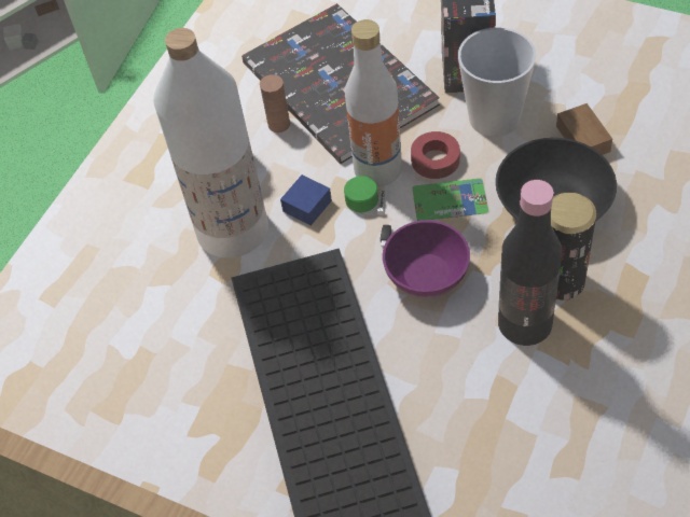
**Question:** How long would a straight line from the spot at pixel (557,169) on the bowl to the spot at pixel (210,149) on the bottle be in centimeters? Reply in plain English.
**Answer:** Straight-line distance, the spot at pixel (557,169) on the bowl to the spot at pixel (210,149) on the bottle: 43.5 centimetres.

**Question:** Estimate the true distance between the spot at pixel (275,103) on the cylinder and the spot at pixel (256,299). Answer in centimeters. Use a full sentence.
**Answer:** The spot at pixel (275,103) on the cylinder and the spot at pixel (256,299) are 26.9 centimetres apart.

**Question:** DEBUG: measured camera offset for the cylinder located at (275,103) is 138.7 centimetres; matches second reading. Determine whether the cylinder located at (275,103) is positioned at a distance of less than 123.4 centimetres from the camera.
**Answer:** no

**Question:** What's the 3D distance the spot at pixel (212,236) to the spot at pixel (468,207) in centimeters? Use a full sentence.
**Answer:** A string stretched from the spot at pixel (212,236) to the spot at pixel (468,207) would measure 30.5 centimetres.

